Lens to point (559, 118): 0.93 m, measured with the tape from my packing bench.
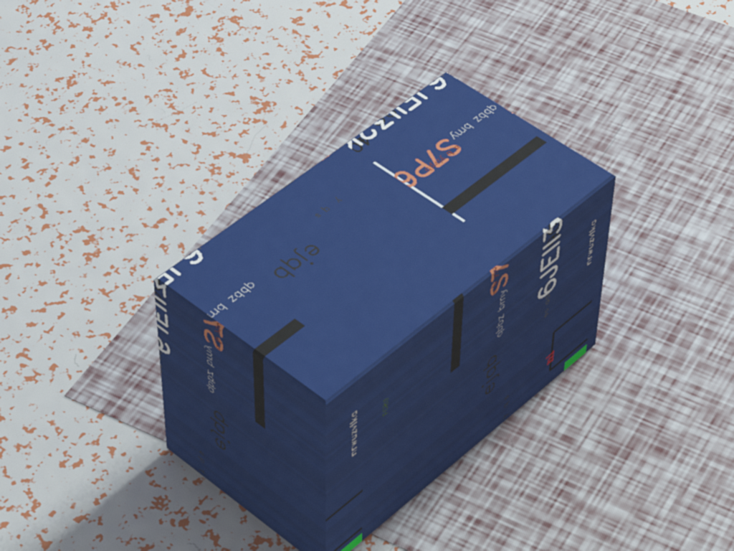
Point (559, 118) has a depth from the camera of 0.93 m.
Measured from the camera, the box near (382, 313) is 0.736 m away.
